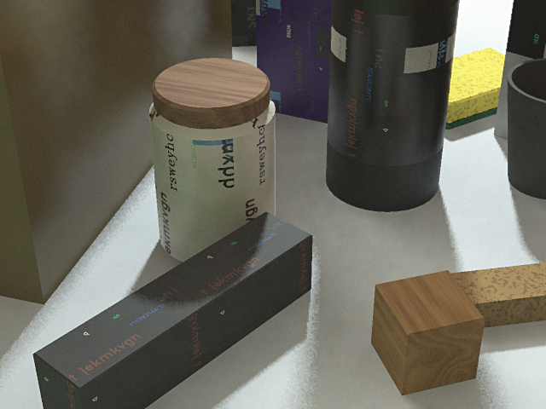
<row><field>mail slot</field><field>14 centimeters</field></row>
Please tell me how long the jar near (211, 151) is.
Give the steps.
Depth ≈ 62.1 cm
Edge pixels: (207, 58), (222, 237)
Size in pixels = √((222 - 207)² + (237 - 58)²) = 180 px
Focal length ≈ 940 px
True size = depth × size in pixels / focal length = 62.1 × 180 / 940 = 11.9 cm
